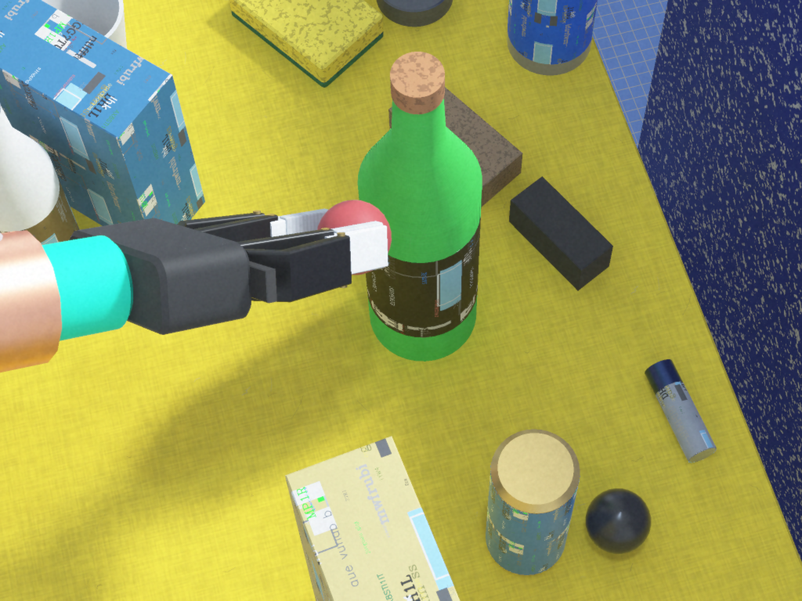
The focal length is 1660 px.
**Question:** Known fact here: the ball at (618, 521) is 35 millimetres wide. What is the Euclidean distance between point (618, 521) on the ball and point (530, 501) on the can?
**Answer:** 94 millimetres

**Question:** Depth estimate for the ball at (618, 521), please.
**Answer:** 886 millimetres

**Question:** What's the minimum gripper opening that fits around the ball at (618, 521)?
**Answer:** 35 millimetres

